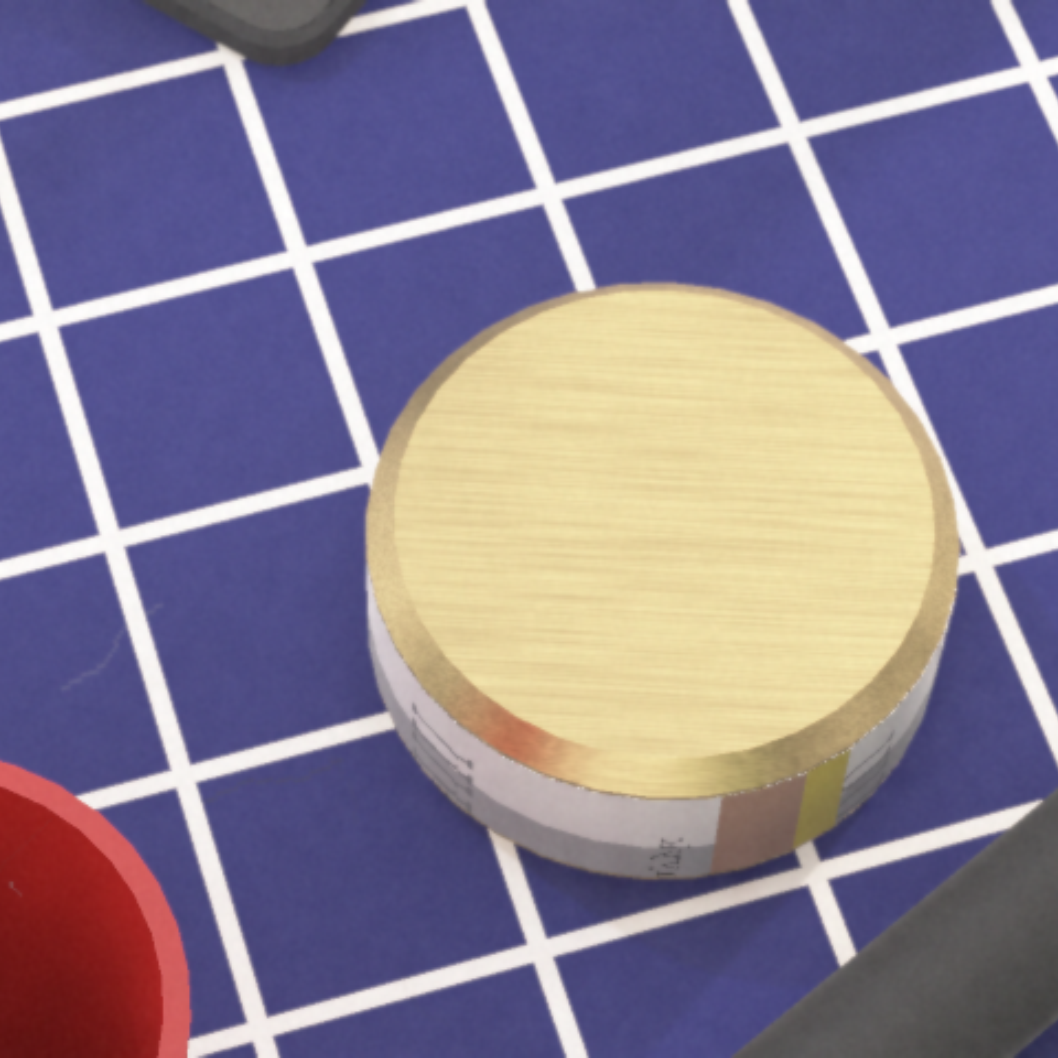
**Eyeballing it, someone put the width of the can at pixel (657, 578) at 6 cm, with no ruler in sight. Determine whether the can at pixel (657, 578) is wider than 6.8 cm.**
Yes

